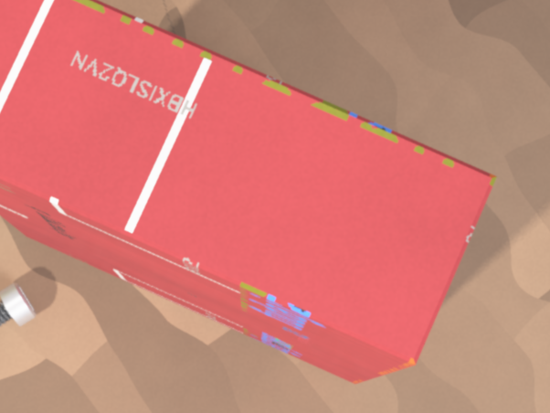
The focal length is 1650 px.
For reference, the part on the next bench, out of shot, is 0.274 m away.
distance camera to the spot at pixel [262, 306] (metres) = 0.322
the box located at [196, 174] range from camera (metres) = 0.298
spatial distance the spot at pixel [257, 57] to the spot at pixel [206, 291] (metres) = 0.14
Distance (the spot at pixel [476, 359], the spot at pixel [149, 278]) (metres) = 0.114
